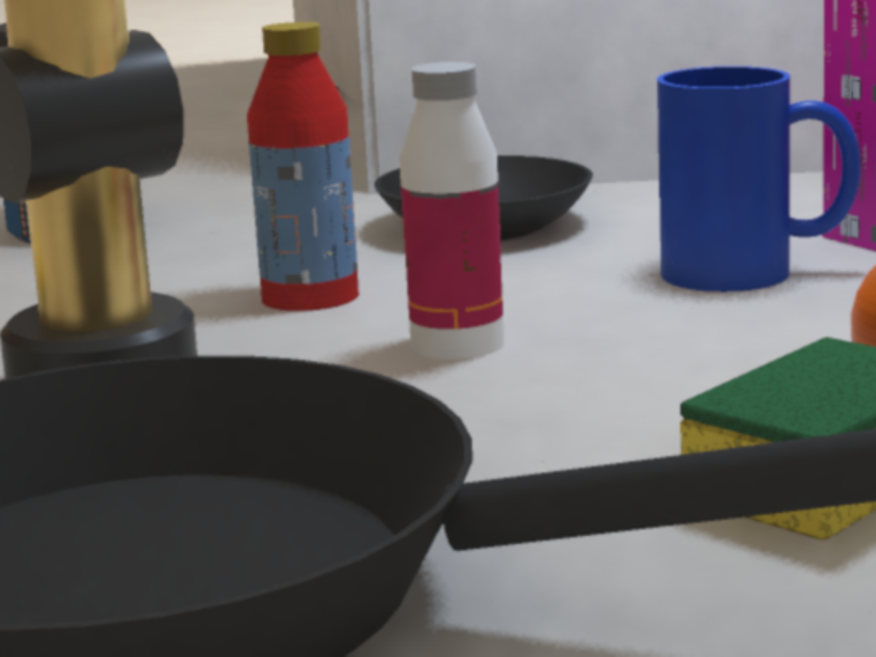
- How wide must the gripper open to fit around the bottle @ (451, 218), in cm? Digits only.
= 4.4
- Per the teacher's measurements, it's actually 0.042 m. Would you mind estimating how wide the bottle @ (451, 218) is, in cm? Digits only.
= 4.2
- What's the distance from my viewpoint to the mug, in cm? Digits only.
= 86.8
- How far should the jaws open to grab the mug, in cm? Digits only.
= 9.9
